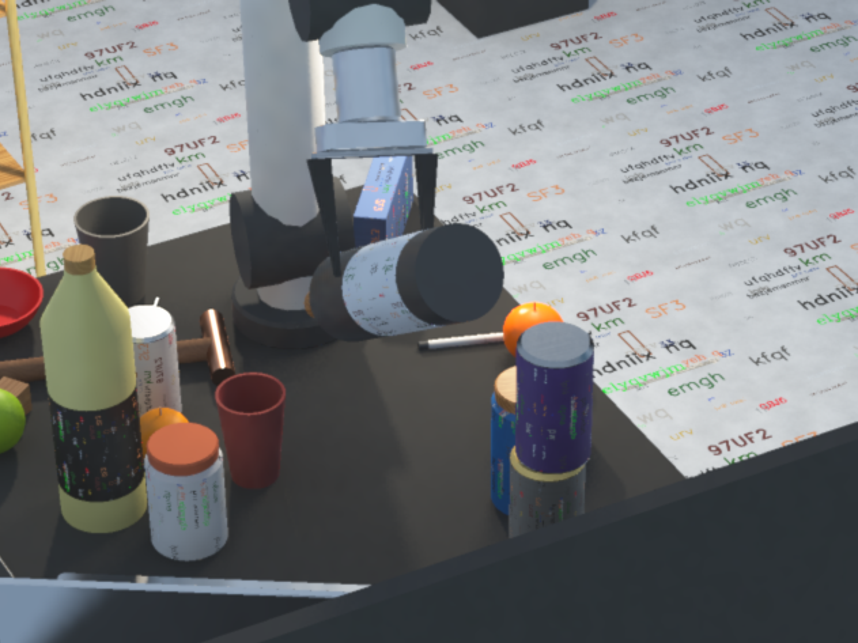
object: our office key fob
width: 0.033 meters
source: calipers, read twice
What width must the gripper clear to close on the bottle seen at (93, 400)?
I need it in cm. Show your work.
Distance from the camera ~ 261.5 cm
Edge pixels: (47, 393), (137, 383)
Span in the image = sqrt((137 - 47)**2 + (393 - 383)**2) = 91 px
Focal length ~ 2670 px
True span = distance from the camera * span in the image / focal length = 261.5 * 91 / 2670 = 8.9 cm
